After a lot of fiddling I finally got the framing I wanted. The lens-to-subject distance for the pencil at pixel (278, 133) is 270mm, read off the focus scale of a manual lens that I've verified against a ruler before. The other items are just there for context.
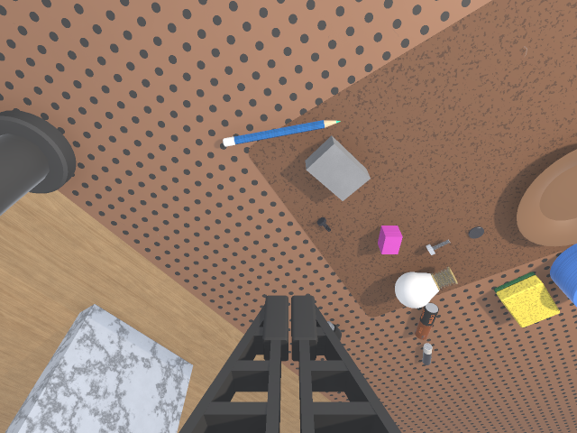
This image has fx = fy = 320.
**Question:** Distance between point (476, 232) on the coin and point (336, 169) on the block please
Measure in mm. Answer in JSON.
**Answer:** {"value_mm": 178}

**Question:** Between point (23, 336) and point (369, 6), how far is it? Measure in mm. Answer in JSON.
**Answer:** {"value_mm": 1703}

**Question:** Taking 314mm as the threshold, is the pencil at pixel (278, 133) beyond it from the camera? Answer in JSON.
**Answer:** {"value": false}

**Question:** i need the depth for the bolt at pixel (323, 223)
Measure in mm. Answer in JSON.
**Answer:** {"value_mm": 323}

